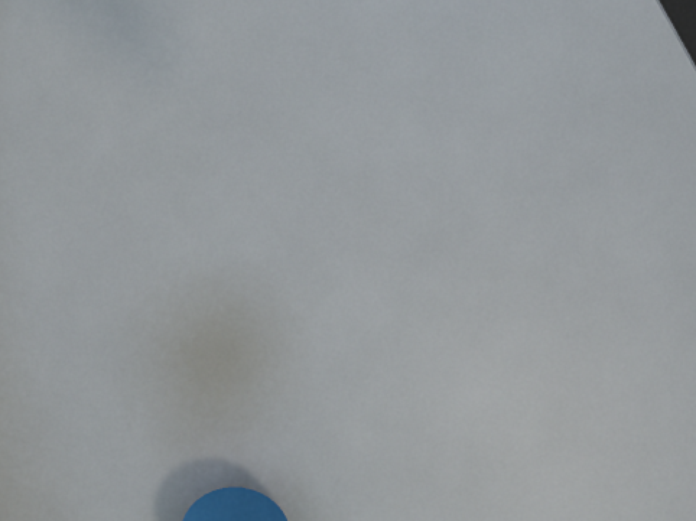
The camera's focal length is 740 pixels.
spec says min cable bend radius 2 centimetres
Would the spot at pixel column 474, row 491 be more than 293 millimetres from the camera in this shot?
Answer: Yes
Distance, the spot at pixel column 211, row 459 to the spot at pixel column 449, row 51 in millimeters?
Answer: 230 millimetres
